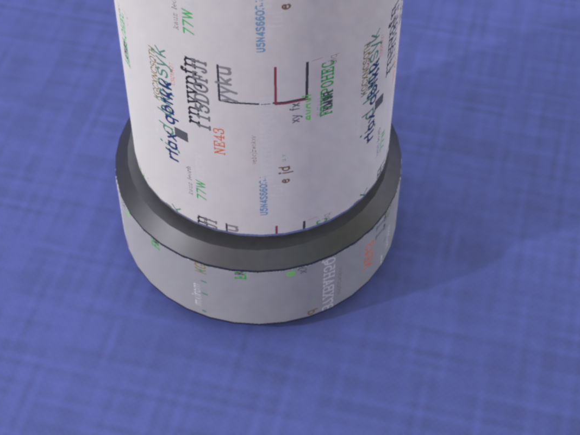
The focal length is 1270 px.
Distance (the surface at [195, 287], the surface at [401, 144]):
97 mm
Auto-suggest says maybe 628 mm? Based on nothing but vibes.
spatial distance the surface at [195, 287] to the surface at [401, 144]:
97 mm
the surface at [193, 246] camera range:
352 mm
